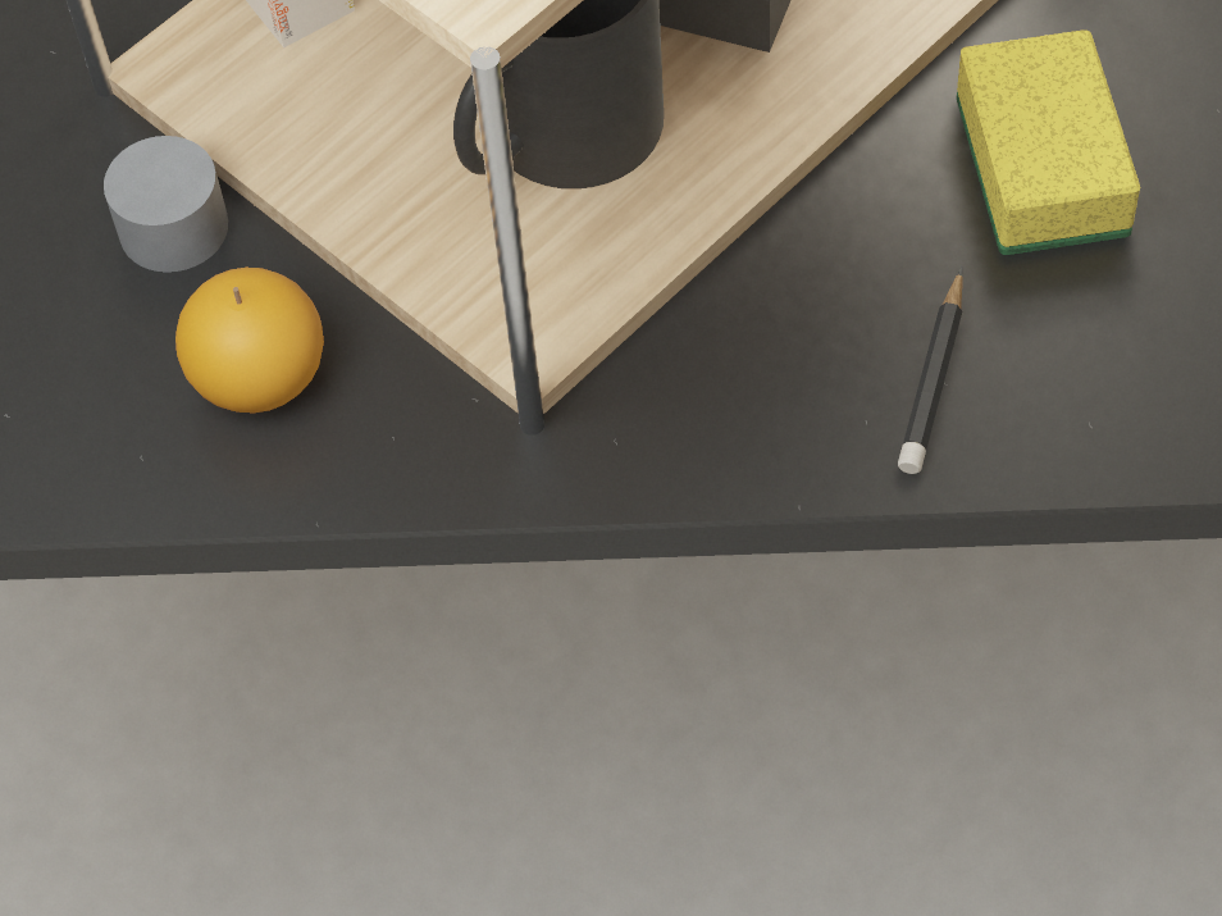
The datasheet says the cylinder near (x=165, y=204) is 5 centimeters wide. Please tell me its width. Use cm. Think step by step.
True span = 5.0 cm (given)
So the width is 5.0 cm.
